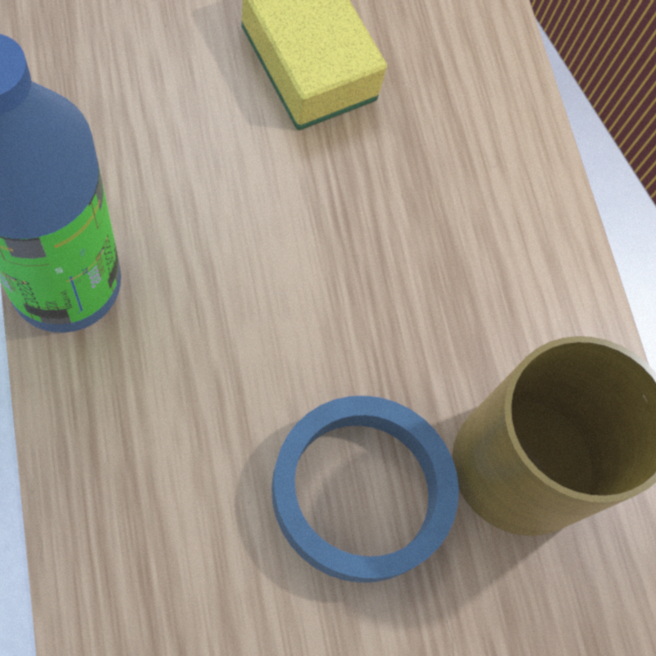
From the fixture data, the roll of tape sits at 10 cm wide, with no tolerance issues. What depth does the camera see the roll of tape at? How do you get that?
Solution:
True span ≈ 10.0 cm, as given
Edges: (287, 539), (440, 437)
Apparent span = sqrt((440 - 287)^2 + (539 - 437)^2) = 184 px
Focal length ≈ 990 px
Distance = focal length * true span / apparent span = 990 * 10.0 / 184 = 53.8 cm
